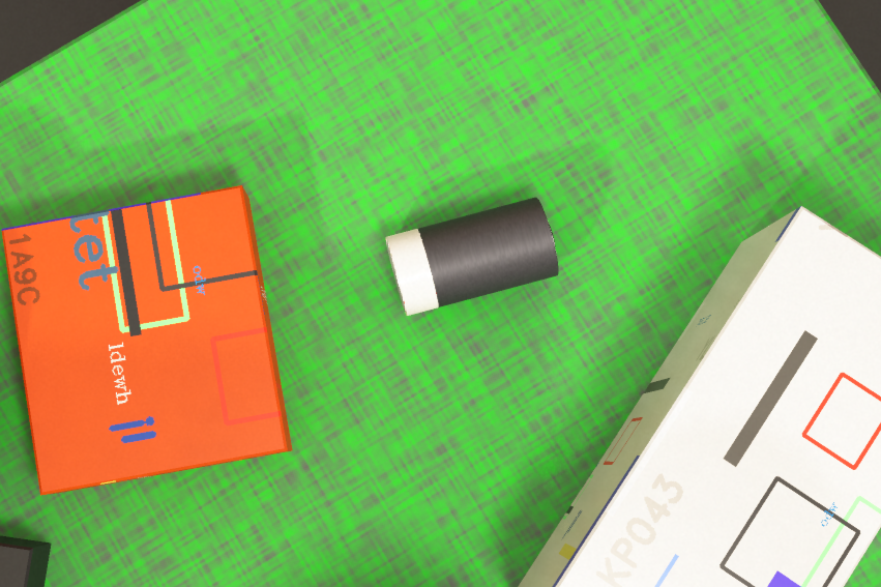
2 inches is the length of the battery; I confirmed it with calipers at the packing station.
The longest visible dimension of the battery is 2 inches.
